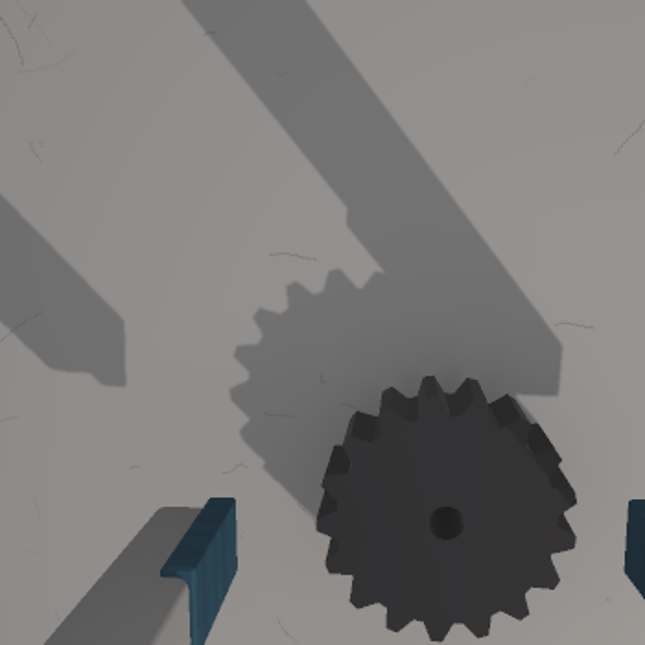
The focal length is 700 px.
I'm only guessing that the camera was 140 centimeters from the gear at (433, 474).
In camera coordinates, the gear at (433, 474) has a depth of 13.4 centimeters.
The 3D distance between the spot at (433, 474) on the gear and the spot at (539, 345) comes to 3.7 centimeters.
